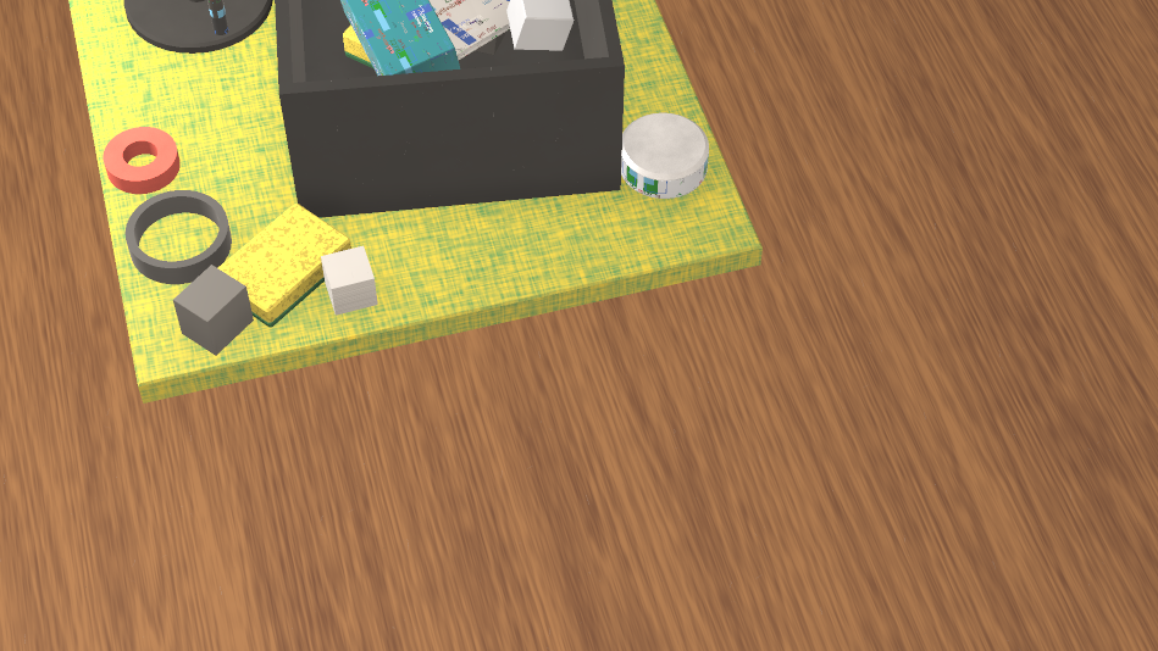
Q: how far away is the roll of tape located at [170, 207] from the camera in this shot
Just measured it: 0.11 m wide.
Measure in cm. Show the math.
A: Physical span = 11.0 cm (as stated)
Opposite edges: (128, 249), (229, 224)
Span in pixels = √((229 − 128)² + (249 − 224)²) = 104 px
Focal length ≈ 1940 px
Depth = focal length × physical span ÷ span in pixels = 1940 × 11.0 ÷ 104 = 205.2 cm
